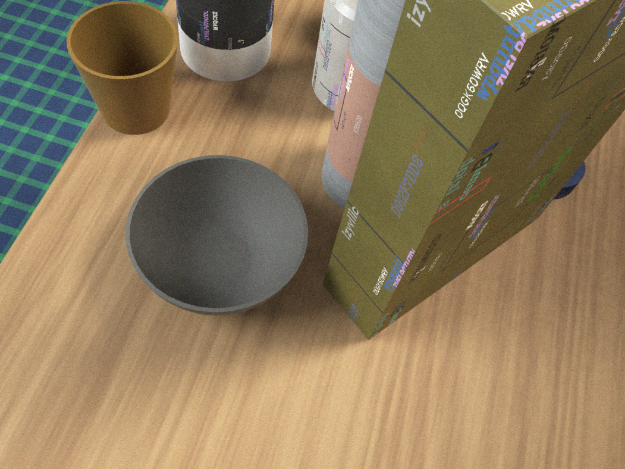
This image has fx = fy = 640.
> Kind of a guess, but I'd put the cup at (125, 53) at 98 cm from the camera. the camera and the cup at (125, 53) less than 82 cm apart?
yes
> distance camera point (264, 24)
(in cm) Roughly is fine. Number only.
57
